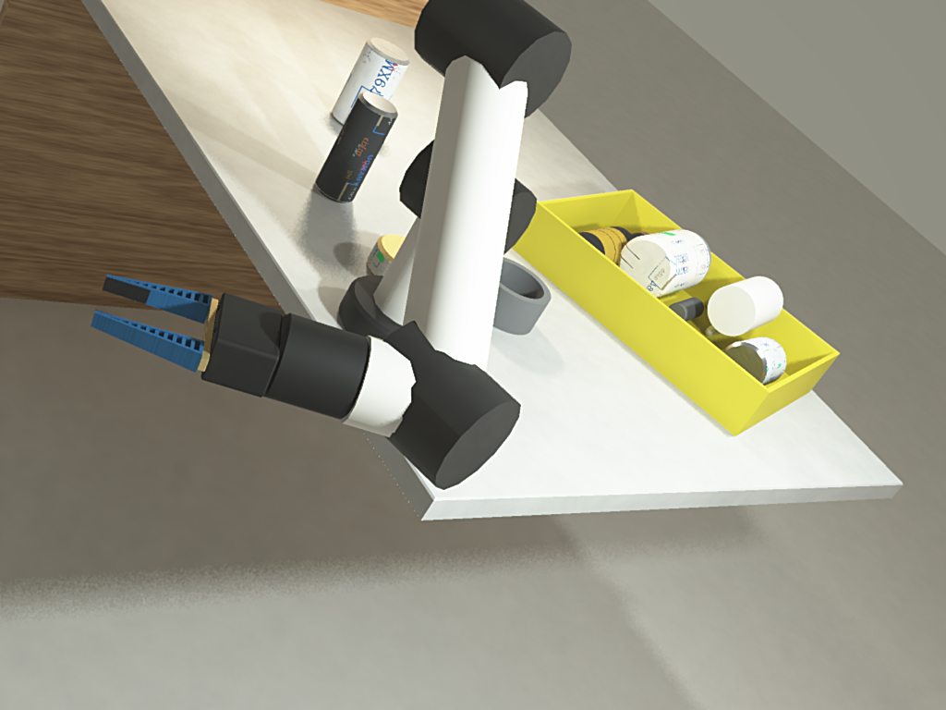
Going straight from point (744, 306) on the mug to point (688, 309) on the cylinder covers 0.09 m.
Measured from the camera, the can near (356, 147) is 1.57 m away.
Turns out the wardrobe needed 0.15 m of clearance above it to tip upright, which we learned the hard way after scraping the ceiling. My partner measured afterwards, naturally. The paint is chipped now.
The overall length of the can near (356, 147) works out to 0.14 m.
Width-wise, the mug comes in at 0.07 m.
